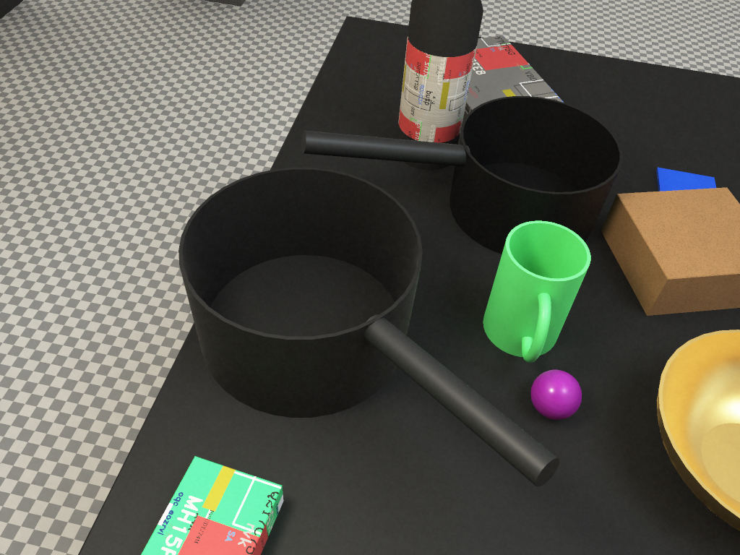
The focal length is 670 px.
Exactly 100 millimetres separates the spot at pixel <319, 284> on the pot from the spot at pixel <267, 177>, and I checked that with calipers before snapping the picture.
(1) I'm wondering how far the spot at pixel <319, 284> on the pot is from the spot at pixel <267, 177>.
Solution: 100 millimetres
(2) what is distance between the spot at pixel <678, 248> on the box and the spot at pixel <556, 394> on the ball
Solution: Straight line: 181 millimetres.
